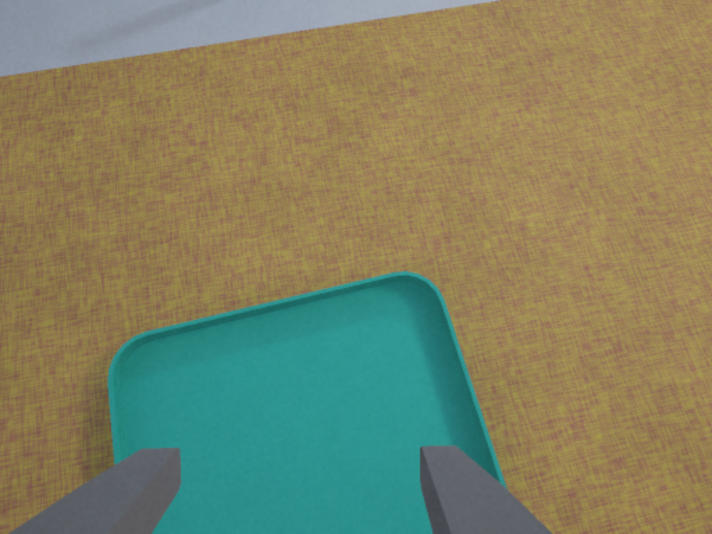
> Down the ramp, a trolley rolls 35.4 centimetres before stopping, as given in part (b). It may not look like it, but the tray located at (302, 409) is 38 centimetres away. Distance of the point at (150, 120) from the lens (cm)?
47.3
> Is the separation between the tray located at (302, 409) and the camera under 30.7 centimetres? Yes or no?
no
